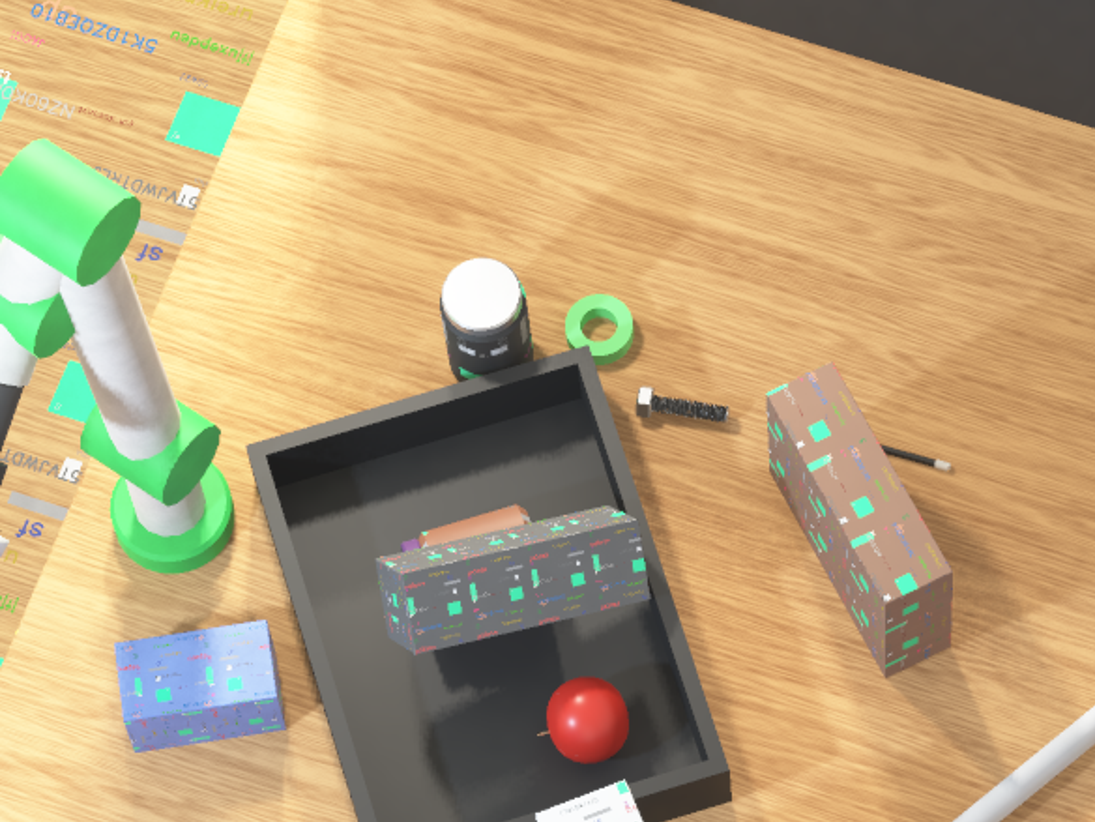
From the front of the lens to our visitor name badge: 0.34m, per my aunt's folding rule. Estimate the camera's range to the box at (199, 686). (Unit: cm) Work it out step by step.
Actual size ≈ 12.9 cm
Edges: (122, 698), (277, 674)
Size in pixels = √((277 − 122)² + (698 − 674)²) = 157 px
Focal length ≈ 5570 px
Depth = focal length × actual size / size in pixels = 5570 × 12.9 / 157 = 457.7 cm
